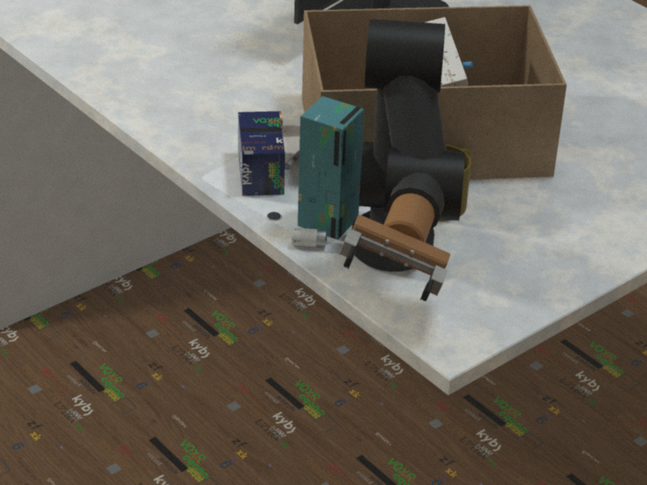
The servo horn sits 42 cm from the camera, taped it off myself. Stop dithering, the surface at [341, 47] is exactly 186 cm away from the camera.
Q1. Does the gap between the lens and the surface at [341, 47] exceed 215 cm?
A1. Nope.

